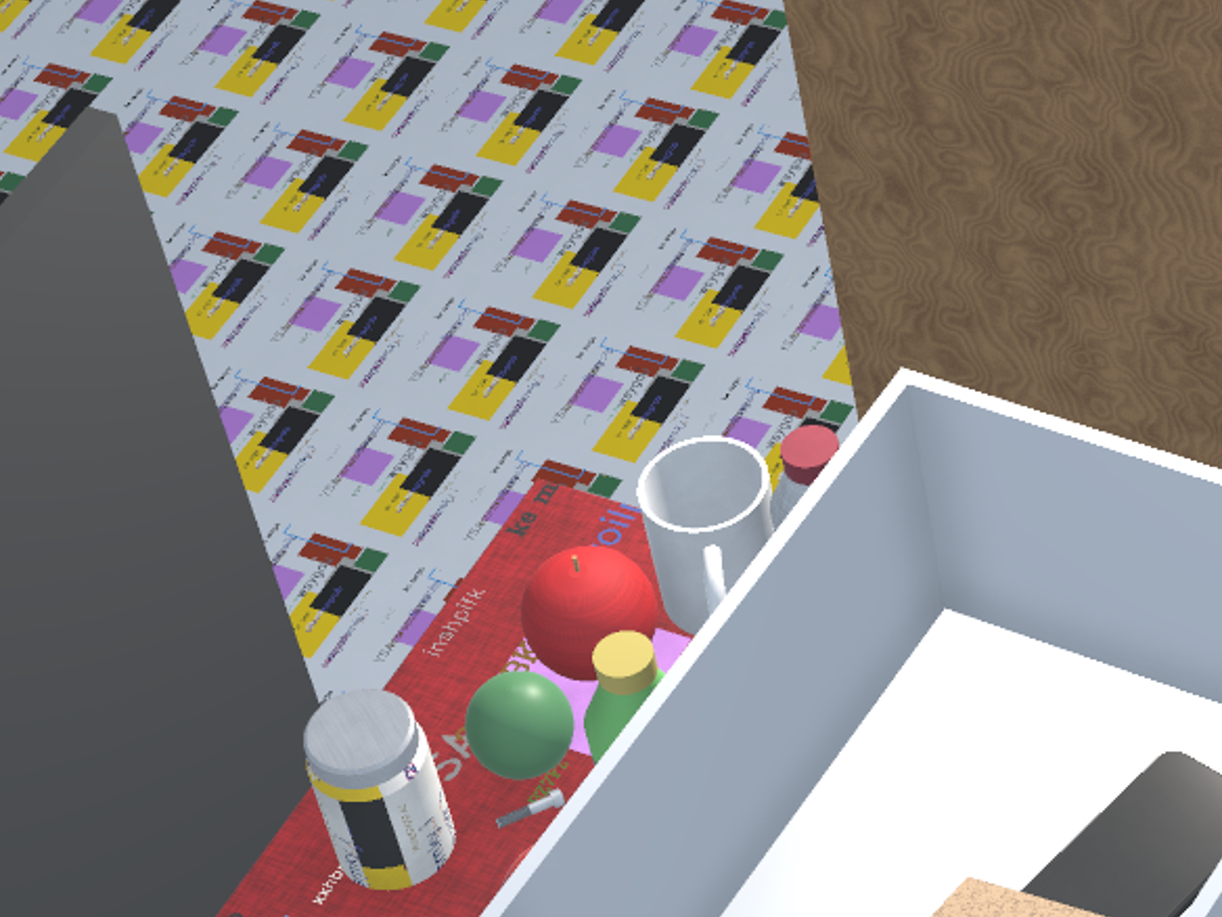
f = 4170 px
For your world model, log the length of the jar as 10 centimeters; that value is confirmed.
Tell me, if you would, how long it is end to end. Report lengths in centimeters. 10 centimeters
